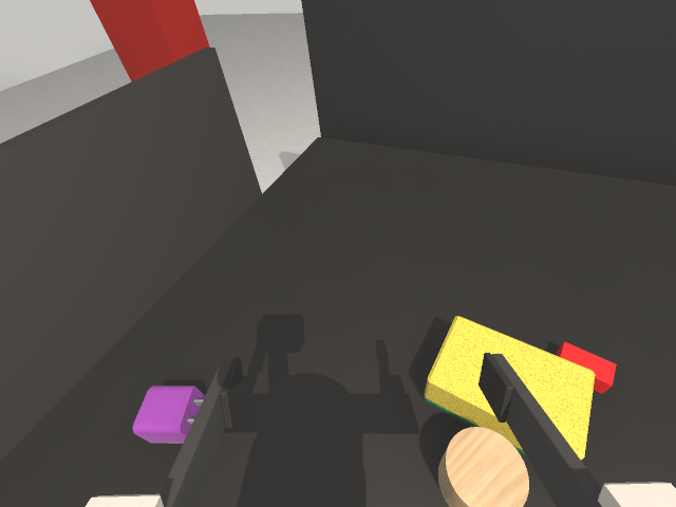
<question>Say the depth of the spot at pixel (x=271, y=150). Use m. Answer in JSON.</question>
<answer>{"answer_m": 1.832}</answer>
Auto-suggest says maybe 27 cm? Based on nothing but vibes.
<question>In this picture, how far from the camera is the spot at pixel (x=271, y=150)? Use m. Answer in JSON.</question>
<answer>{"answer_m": 1.832}</answer>
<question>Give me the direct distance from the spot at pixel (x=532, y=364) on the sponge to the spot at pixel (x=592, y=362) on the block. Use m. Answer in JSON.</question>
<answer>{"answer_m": 0.056}</answer>
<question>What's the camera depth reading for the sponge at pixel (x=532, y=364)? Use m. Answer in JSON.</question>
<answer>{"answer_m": 0.217}</answer>
